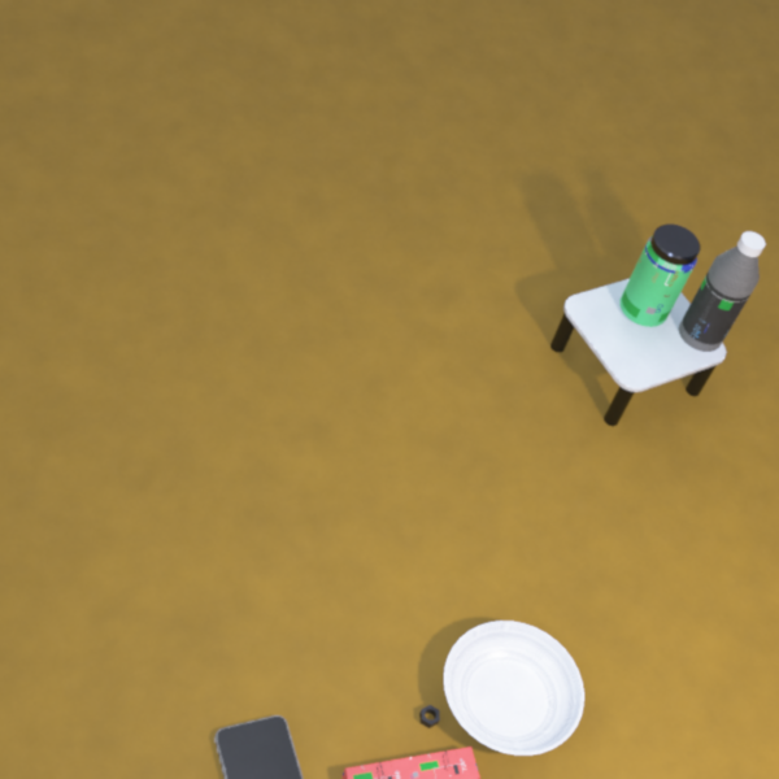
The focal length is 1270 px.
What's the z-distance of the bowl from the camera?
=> Approximately 4.5 feet.
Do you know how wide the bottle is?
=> Approximately 0.2 feet.
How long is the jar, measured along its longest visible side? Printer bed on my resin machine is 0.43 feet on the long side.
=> Approximately 0.5 feet.
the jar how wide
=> Approximately 0.2 feet.
